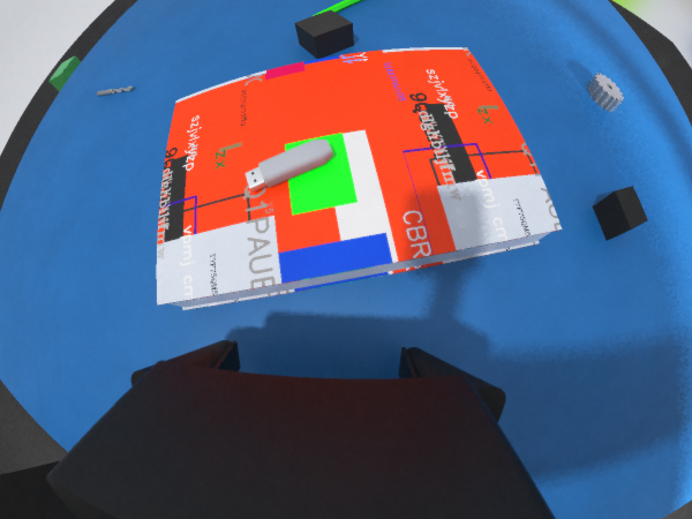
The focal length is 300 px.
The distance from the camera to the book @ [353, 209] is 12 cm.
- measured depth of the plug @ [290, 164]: 11.8 cm
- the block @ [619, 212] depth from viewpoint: 11.5 cm
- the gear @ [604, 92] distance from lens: 14.6 cm
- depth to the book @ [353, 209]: 12 cm
